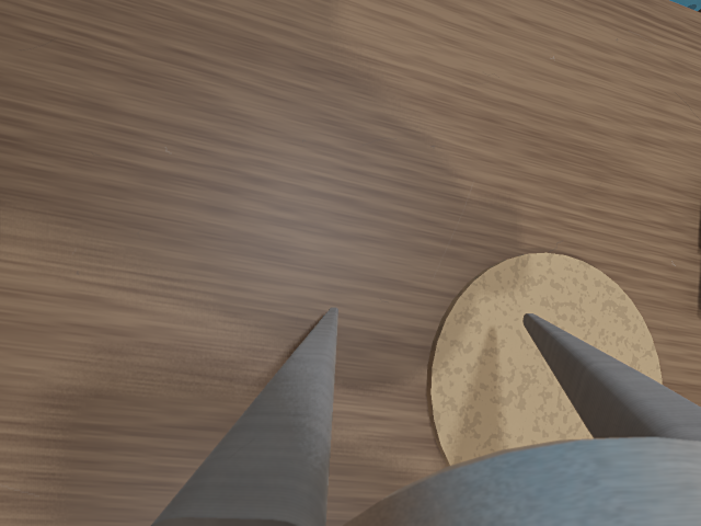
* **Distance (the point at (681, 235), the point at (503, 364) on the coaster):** 11.4 cm
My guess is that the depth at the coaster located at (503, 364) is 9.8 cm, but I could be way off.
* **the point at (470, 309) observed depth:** 15.5 cm
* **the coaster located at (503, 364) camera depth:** 15.5 cm
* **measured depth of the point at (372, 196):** 15.6 cm
